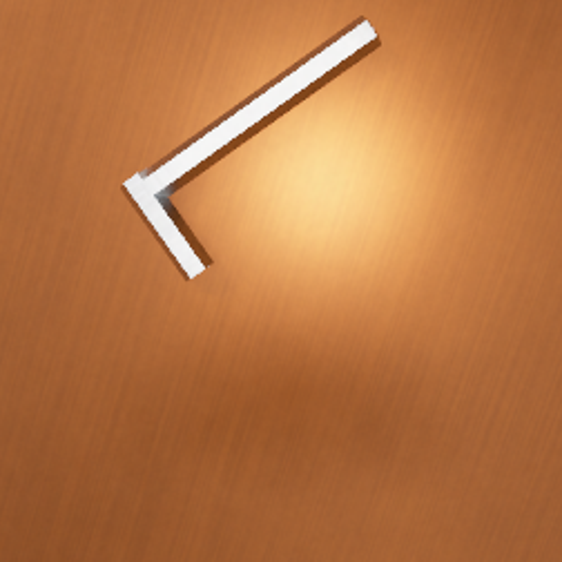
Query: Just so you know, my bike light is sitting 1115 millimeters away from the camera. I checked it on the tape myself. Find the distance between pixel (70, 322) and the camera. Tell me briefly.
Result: The scene depth at pixel (70, 322) is 210 millimeters.
